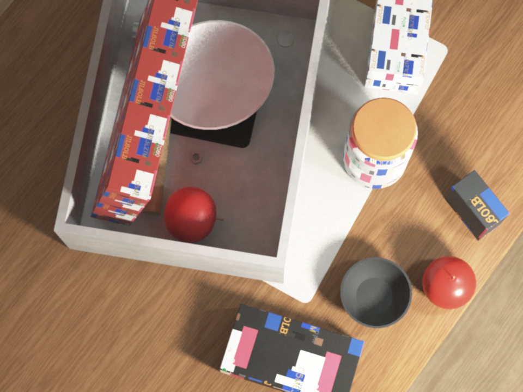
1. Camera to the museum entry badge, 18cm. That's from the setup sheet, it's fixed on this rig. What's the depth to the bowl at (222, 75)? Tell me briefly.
Somewhere near 165cm.
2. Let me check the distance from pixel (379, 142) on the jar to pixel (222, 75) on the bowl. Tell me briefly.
I'd say 28cm.
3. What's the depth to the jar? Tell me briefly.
The camera is 149cm from the jar.
